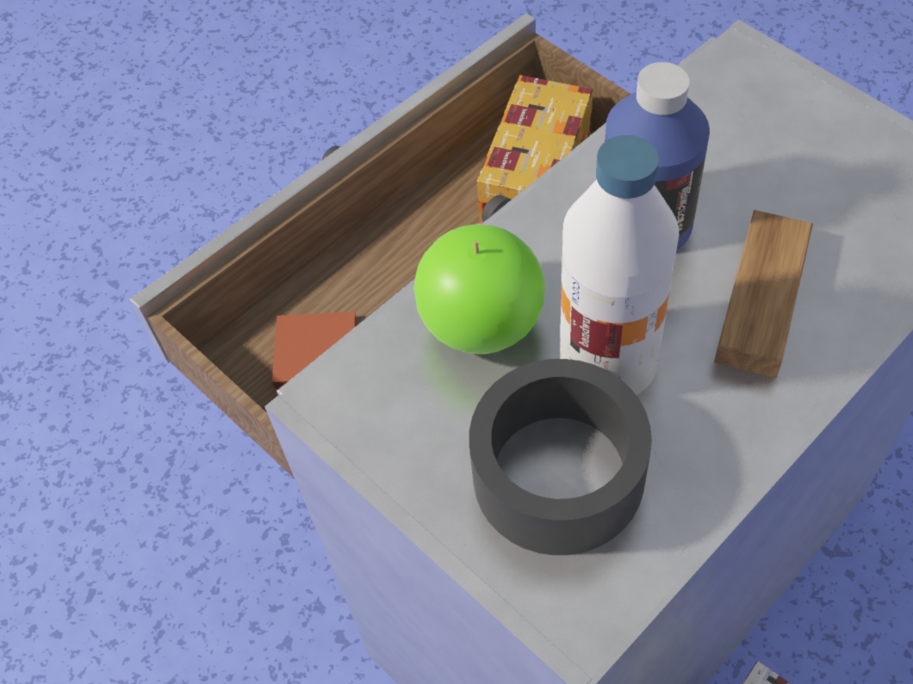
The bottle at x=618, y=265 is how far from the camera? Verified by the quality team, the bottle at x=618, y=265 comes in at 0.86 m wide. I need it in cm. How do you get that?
0.86 m can't be right, so I'll go by the picture.
Actual span ≈ 5.9 cm
Edges: (562, 253), (673, 270)
Span in pixels = √((673 − 562)² + (270 − 253)²) = 112 px
Focal length ≈ 1120 px
Depth = focal length × actual span / span in pixels = 1120 × 5.9 / 112 = 59.0 cm
